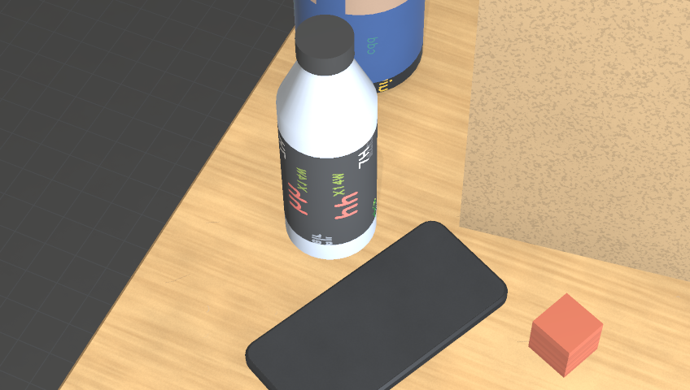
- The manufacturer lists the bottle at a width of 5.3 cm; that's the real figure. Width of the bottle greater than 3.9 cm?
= yes
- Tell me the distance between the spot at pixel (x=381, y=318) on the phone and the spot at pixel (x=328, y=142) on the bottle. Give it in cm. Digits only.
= 11.6
